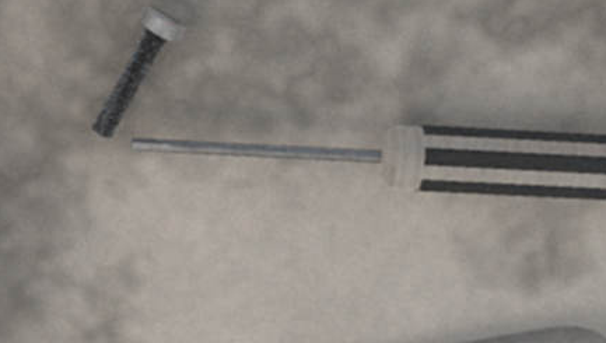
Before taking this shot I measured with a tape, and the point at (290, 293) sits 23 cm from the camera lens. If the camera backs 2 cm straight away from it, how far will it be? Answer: 25 cm
